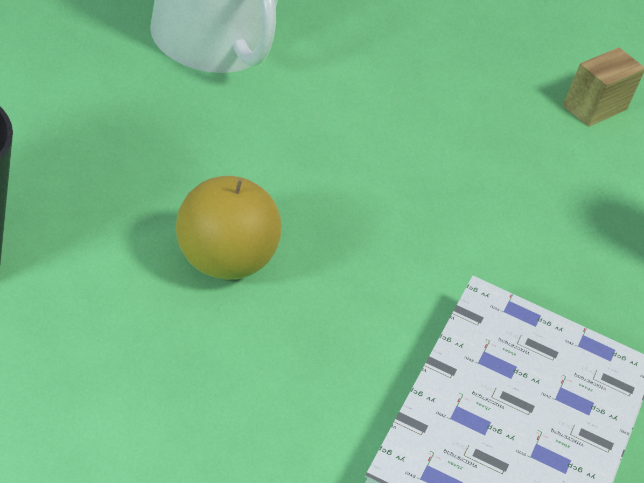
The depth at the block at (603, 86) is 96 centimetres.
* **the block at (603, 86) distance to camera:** 96 centimetres
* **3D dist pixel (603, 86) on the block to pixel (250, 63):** 22.6 centimetres
